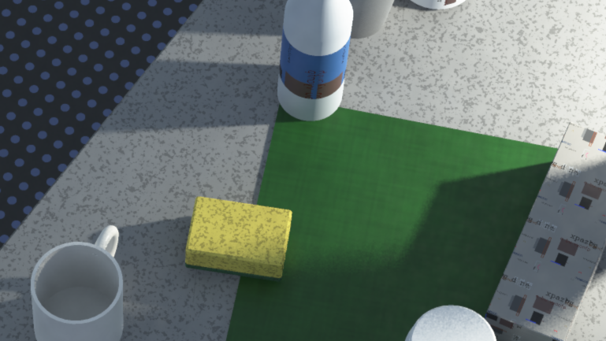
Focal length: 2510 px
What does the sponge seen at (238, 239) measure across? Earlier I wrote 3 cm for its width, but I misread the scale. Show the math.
Distance from the camera ≈ 218.6 cm
Endpoints: (189, 231), (286, 246)
Span in the image = sqrt((286 - 189)^2 + (246 - 231)^2) = 98 px
Physical span = distance from the camera * span in the image / focal length = 218.6 * 98 / 2510 = 8.5 cm
